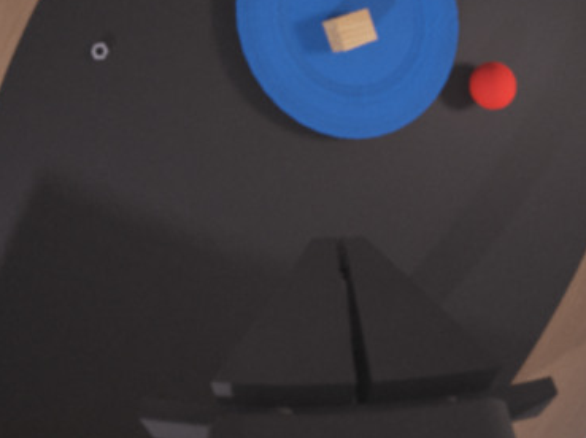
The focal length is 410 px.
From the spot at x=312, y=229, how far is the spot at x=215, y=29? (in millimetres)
227 millimeters

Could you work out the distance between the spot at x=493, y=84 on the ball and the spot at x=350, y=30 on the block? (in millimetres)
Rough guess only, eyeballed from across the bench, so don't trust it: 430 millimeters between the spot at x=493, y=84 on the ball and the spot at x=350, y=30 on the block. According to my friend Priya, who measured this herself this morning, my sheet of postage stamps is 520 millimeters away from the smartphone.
181 millimeters

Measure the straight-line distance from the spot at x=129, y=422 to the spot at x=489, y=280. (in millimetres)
545 millimeters

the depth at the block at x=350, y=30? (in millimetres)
344 millimeters

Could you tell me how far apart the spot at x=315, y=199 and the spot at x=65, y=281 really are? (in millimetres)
274 millimeters

